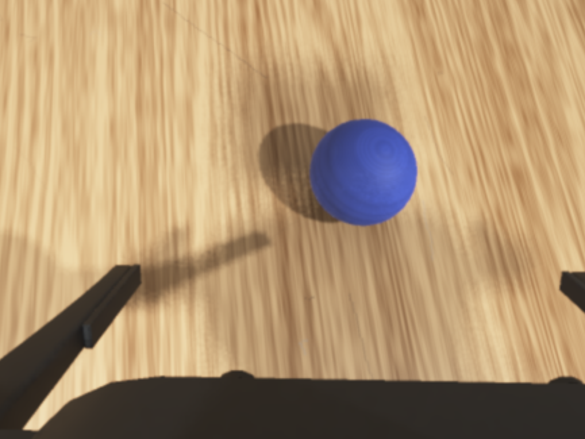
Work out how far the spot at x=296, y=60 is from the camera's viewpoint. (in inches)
8.8 in
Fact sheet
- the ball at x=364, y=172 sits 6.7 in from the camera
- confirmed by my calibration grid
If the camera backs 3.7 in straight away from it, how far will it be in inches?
10.4 in
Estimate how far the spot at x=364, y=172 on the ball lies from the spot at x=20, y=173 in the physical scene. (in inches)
4.6 in
